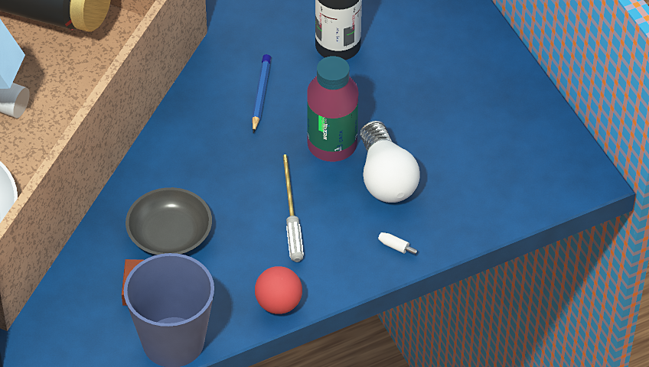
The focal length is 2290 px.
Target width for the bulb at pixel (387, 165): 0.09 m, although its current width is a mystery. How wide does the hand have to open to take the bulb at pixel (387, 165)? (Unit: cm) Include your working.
Depth ≈ 211.8 cm
Edge pixels: (364, 180), (401, 147)
Size in pixels = √((401 - 364)² + (180 - 147)²) = 50 px
Physical size = depth × size in pixels / focal length = 211.8 × 50 / 2290 = 4.6 cm
